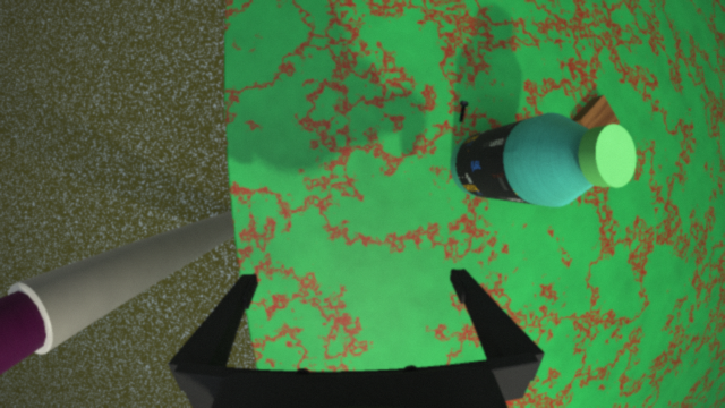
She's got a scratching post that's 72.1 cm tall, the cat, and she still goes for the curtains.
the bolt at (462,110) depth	29.5 cm
